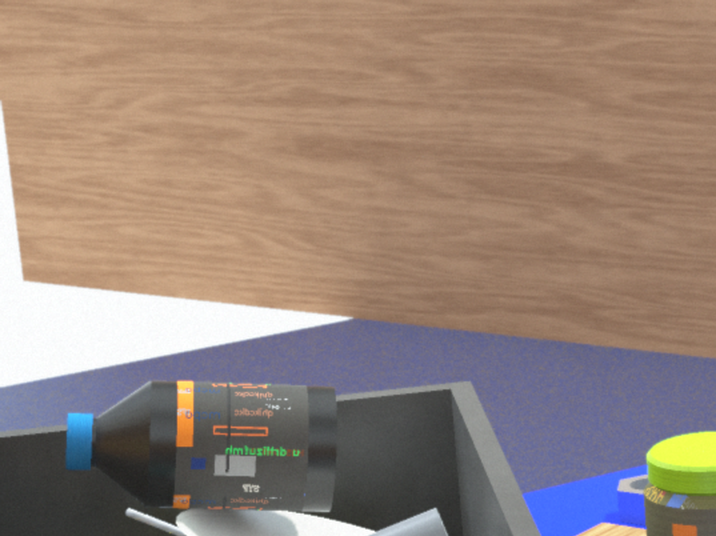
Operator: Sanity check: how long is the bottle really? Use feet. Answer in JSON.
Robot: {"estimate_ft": 0.5}
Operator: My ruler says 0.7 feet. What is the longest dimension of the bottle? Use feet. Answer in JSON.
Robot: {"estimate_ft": 0.7}
